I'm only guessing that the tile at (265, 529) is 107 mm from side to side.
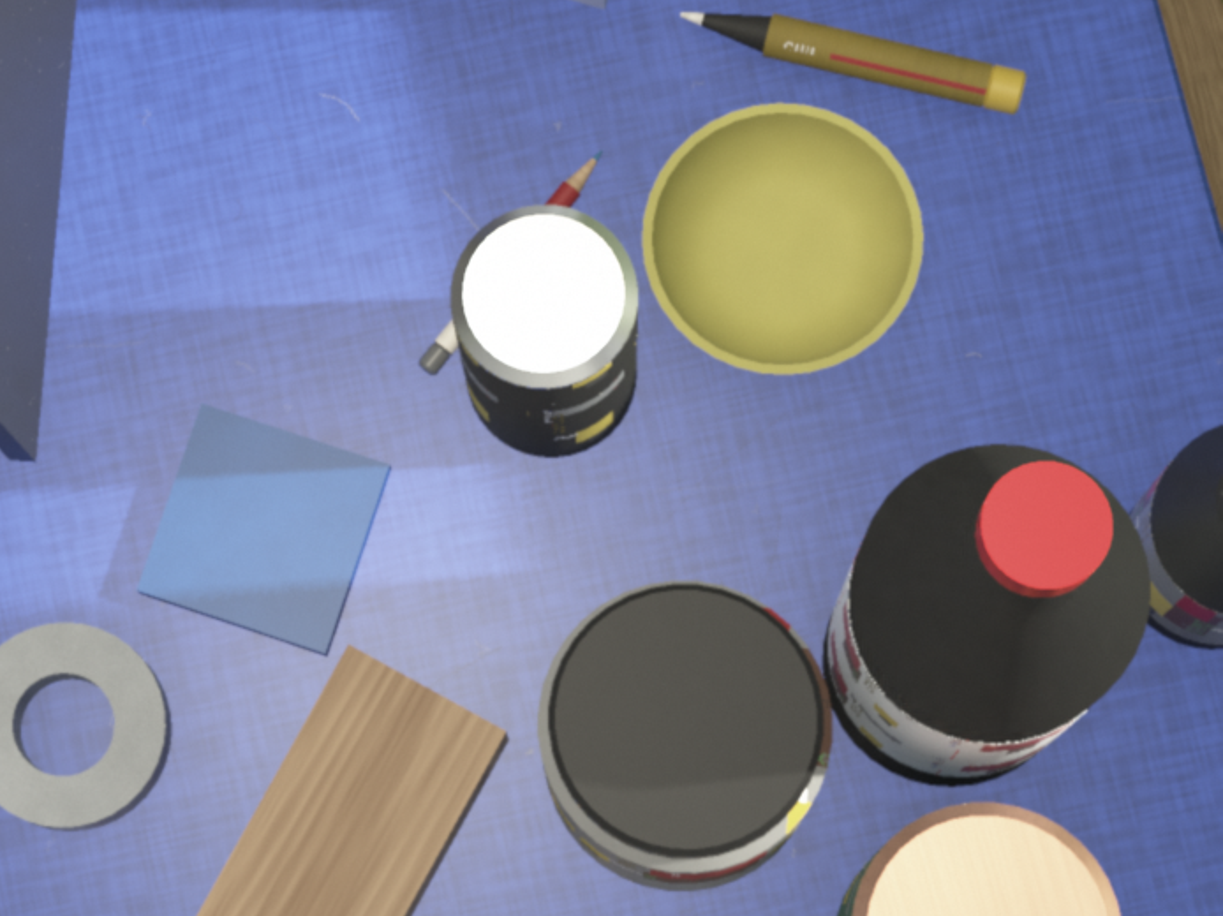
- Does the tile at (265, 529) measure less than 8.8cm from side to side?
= Yes
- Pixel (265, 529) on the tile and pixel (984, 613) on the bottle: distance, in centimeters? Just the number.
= 30.8
